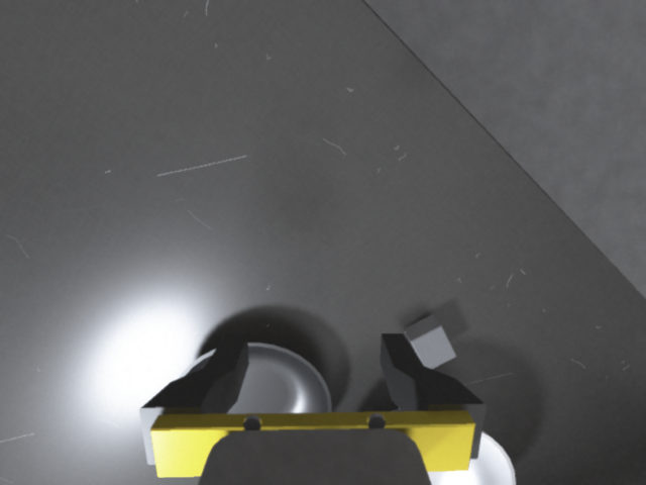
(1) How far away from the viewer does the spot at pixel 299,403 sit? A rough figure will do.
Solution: Roughly 30 centimeters.
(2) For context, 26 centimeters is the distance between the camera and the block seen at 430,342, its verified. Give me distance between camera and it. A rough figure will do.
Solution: The camera is 26 centimeters from the block seen at 430,342.
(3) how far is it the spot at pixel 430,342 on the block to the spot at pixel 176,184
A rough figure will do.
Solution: Straight line: 22 centimeters.
